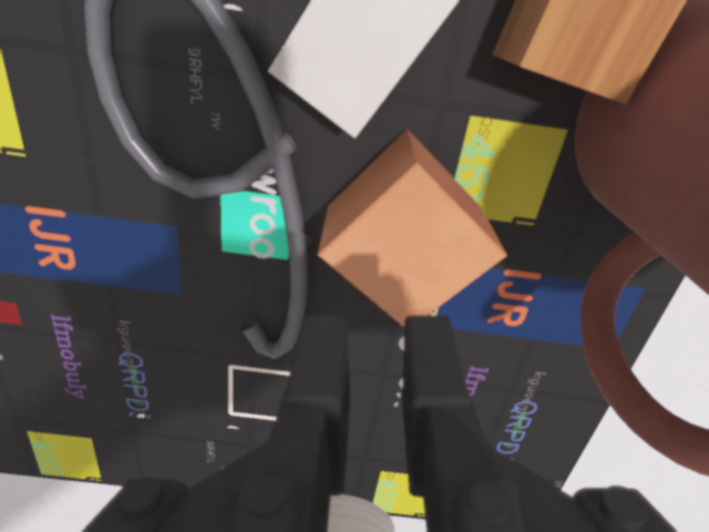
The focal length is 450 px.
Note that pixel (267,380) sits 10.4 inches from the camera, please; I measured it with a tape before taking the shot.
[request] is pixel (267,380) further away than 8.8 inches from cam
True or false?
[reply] True
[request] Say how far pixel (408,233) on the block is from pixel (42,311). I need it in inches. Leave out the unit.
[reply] 8.2
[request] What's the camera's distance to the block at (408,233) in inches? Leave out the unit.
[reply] 6.3
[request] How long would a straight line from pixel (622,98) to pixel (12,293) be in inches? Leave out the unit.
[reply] 11.4
